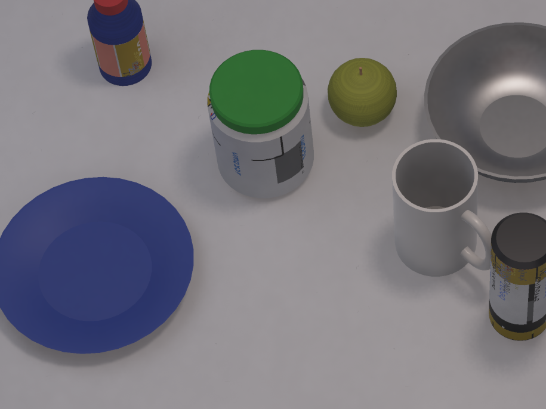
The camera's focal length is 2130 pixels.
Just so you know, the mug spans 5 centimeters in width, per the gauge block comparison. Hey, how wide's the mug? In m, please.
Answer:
0.05 metres
